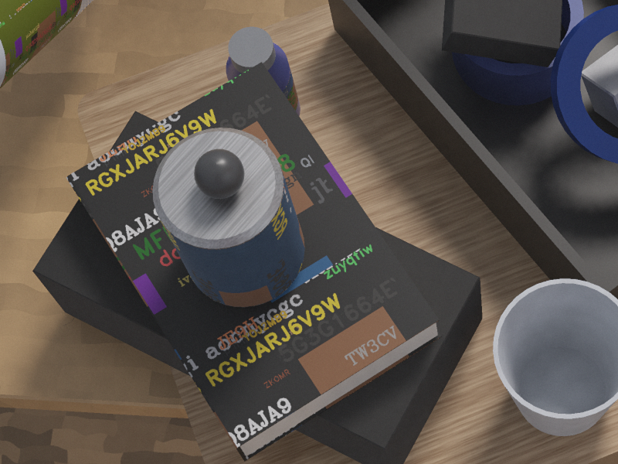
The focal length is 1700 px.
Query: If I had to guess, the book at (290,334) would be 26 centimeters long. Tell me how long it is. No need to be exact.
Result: 21 centimeters
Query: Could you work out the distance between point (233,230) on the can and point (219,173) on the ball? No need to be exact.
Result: 4 centimeters
